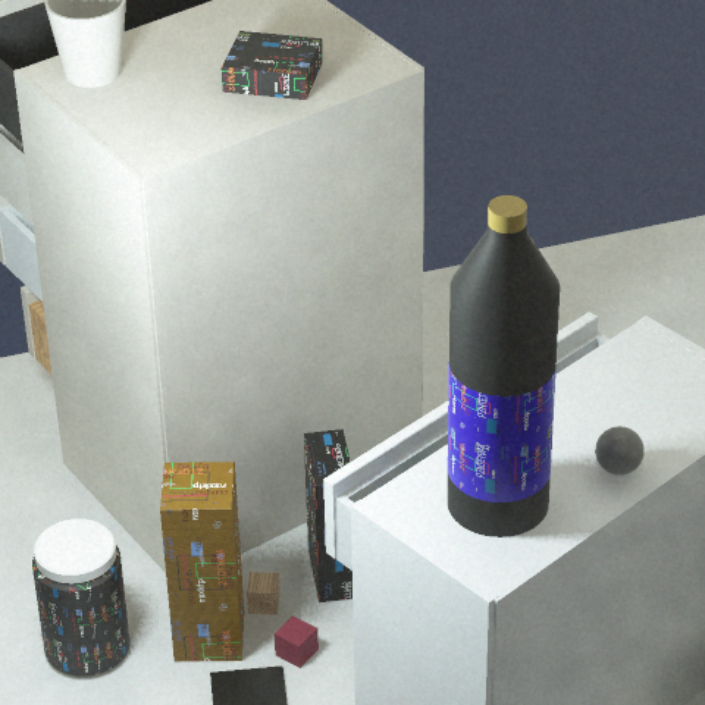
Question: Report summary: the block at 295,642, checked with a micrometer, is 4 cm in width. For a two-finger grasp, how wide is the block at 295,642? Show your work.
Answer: Actual size = 4.0 cm, as given
No estimate is needed, so the answer is 4.0 cm.
